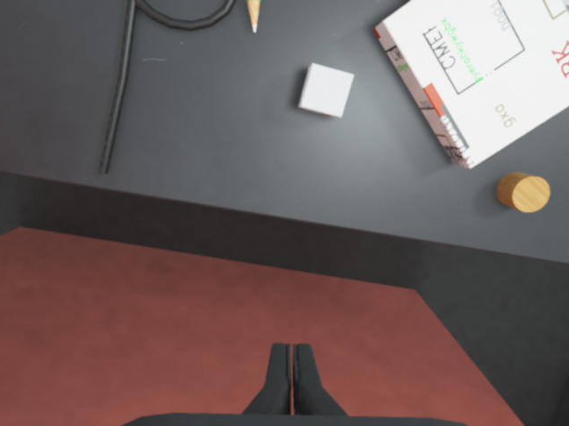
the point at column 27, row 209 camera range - 39.3 inches
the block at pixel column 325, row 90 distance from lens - 11.3 inches
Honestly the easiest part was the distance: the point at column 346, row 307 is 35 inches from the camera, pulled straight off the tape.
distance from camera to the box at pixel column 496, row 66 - 11.3 inches
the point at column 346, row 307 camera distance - 35 inches
